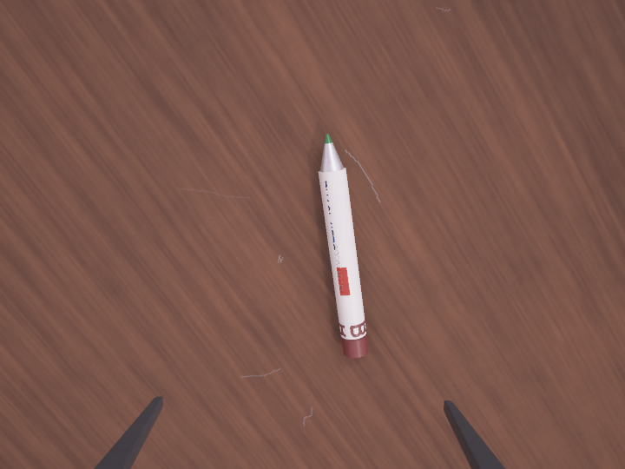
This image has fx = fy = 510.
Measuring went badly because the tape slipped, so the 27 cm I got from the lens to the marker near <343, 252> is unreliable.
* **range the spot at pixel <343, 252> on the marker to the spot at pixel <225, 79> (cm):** 11
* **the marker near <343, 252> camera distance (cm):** 26
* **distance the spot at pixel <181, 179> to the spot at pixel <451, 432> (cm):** 22
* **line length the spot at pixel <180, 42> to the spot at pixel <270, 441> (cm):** 23
